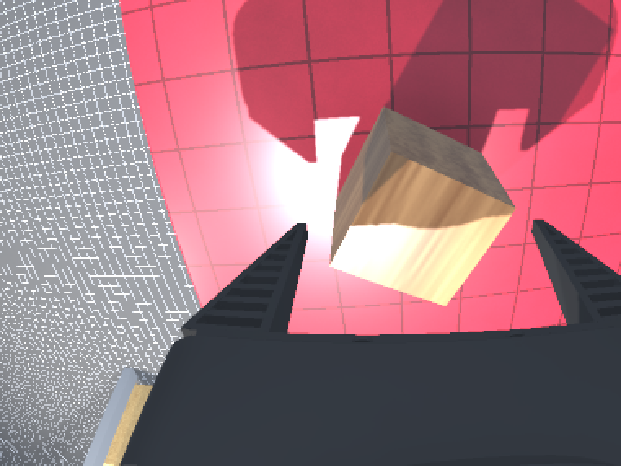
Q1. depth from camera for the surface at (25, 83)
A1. 105 cm

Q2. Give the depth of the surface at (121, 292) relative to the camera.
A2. 144 cm

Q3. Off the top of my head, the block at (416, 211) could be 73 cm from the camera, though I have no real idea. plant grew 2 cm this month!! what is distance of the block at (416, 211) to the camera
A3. 13 cm

